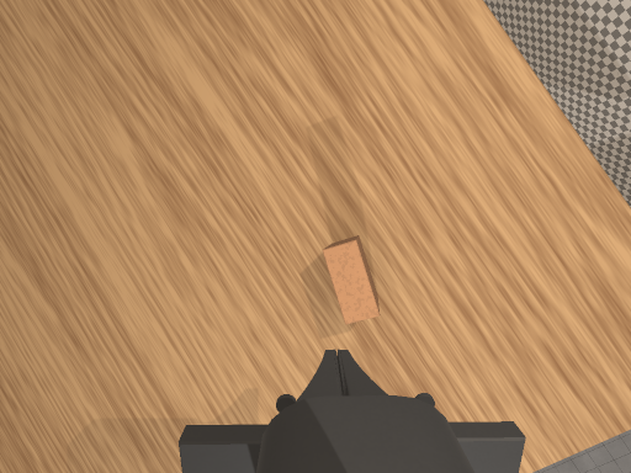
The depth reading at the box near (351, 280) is 25.5 cm.
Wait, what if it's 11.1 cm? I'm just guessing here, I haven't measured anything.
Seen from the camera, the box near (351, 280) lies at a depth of 25.5 cm.
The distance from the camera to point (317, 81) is 32.1 cm.
